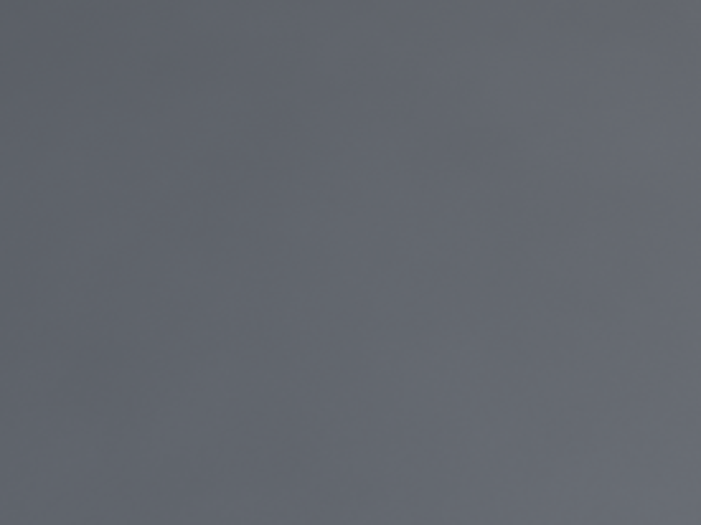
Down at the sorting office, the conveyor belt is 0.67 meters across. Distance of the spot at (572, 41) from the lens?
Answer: about 0.209 meters
